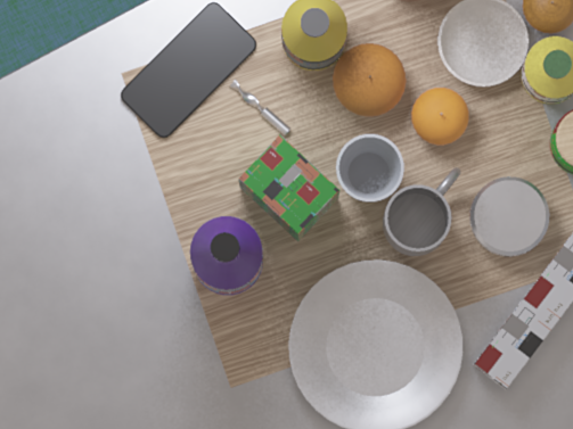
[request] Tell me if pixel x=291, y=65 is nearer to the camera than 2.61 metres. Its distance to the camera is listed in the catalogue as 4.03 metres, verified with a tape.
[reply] no
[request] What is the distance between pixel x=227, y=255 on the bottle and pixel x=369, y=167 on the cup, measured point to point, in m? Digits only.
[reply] 0.26
